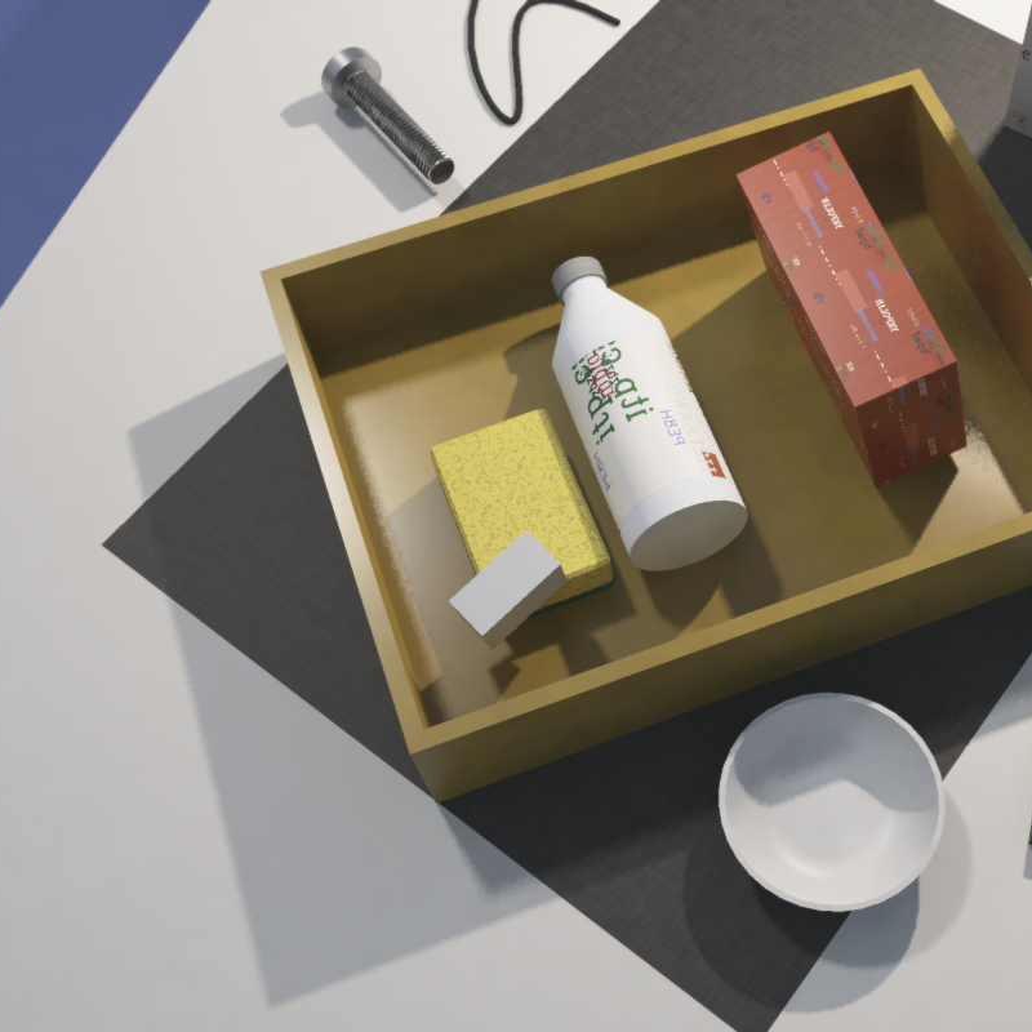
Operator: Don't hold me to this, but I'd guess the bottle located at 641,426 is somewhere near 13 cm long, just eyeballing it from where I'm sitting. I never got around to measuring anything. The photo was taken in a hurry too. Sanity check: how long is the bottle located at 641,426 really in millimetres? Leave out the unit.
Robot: 191
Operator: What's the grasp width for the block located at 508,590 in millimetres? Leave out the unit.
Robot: 32
